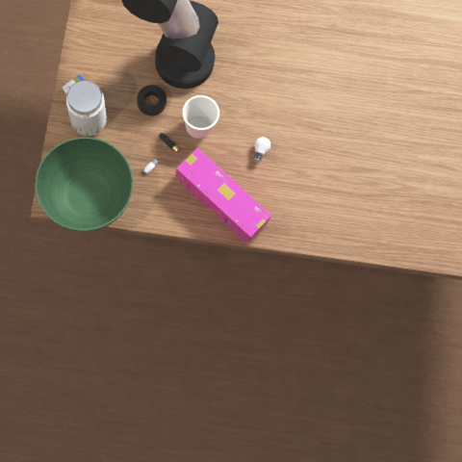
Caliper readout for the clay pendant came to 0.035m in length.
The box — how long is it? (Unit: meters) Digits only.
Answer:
0.21
